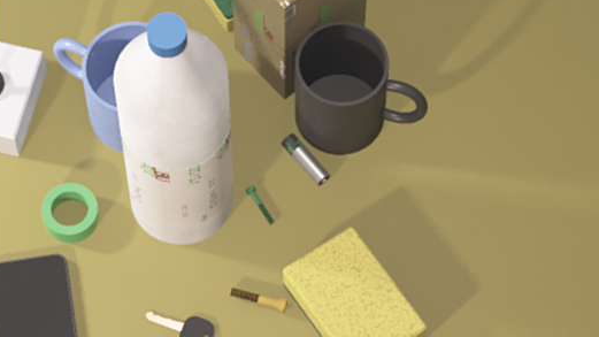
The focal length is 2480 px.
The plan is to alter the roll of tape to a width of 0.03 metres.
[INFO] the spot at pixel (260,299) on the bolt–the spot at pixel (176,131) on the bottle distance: 0.23 metres
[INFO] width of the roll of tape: 0.05 metres
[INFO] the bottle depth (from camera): 1.89 metres
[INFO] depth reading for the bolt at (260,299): 2.06 metres
